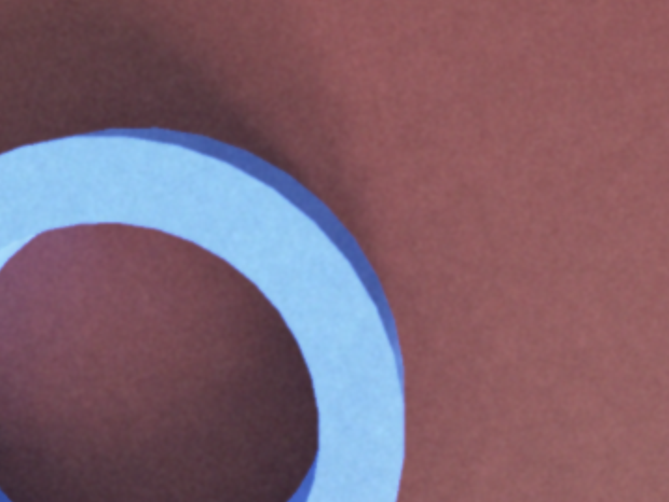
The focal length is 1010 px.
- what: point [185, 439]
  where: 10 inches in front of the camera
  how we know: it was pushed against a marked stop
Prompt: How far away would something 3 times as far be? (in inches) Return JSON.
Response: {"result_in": 30}

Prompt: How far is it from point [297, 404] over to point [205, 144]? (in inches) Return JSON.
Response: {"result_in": 2.7}

